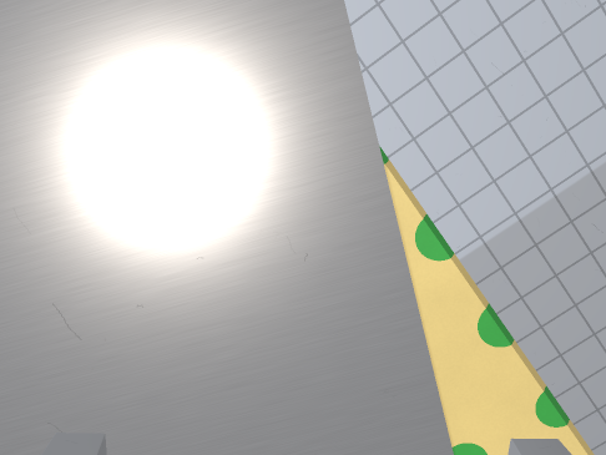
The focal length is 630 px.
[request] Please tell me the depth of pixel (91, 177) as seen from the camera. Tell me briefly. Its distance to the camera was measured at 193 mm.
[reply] It's 193 mm.
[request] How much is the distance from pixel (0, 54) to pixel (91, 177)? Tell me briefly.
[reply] Straight line: 44 mm.
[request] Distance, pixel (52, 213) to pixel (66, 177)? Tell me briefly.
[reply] I get 13 mm.
